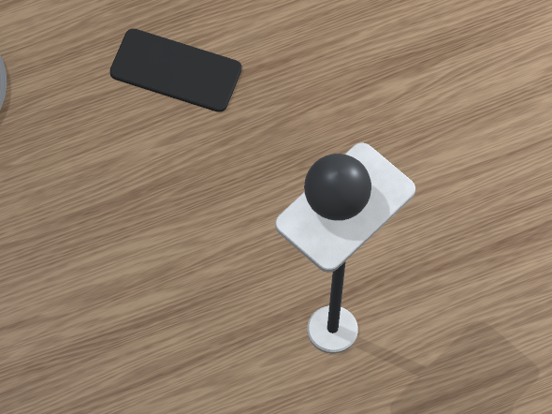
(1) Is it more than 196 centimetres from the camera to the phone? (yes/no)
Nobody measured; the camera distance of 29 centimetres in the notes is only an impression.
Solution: yes
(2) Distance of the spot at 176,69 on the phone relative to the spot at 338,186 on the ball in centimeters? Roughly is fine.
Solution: 53 centimetres
